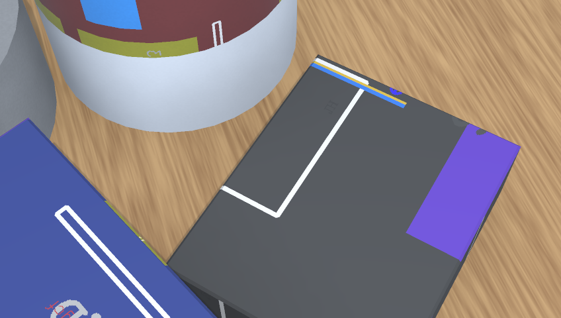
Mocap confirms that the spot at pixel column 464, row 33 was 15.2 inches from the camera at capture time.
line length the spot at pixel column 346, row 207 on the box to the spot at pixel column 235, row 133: 3.1 inches
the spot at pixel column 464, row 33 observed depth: 15.2 inches
